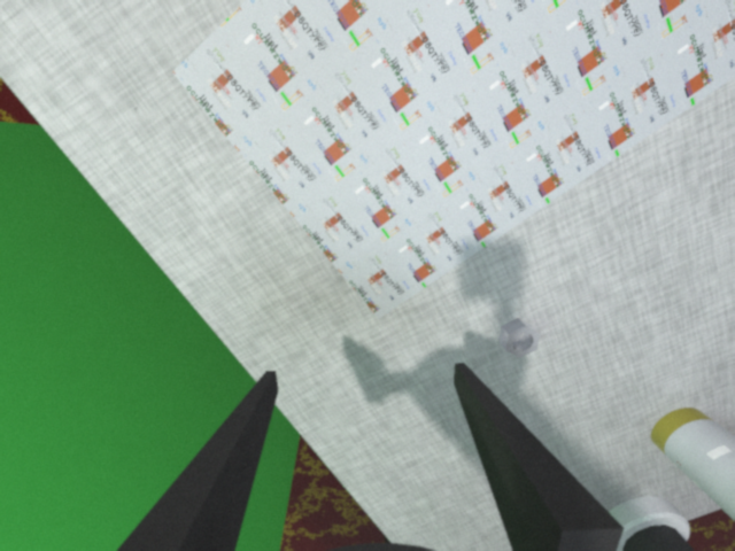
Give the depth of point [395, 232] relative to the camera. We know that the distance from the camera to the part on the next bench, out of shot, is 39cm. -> It's 23.1cm away.
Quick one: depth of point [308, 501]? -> It's roughly 166.7cm from the lens.
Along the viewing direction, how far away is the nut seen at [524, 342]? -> I'd estimate 26.4cm.
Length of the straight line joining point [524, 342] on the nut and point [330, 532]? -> I'd say 205.3cm.
